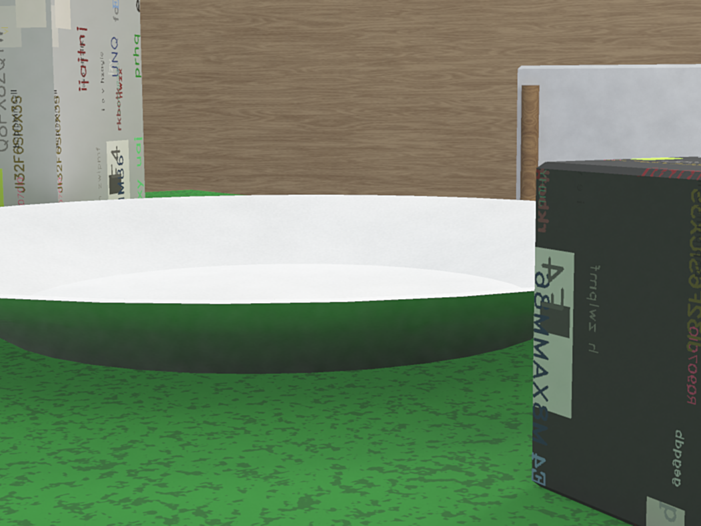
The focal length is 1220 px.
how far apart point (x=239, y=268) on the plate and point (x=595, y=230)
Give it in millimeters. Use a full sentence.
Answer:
Between point (x=239, y=268) on the plate and point (x=595, y=230), the distance is 200 millimeters.
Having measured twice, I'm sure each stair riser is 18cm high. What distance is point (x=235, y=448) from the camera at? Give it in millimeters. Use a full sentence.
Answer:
The z-distance from the camera to point (x=235, y=448) is 176 millimeters.
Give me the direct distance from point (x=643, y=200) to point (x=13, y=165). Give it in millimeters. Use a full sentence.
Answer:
As the crow flies, point (x=643, y=200) to point (x=13, y=165) is 266 millimeters.
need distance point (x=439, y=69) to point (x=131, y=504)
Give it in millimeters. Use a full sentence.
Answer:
A straight line from point (x=439, y=69) to point (x=131, y=504) would be 3695 millimeters long.
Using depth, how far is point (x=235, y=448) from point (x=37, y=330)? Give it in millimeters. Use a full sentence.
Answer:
Between point (x=235, y=448) and point (x=37, y=330), the distance is 60 millimeters.
